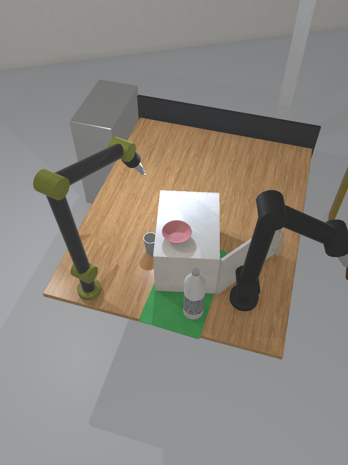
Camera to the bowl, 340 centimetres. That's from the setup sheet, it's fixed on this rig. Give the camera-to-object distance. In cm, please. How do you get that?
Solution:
Depth ≈ 340.0 cm (as stated)
So the depth is 340.0 cm.
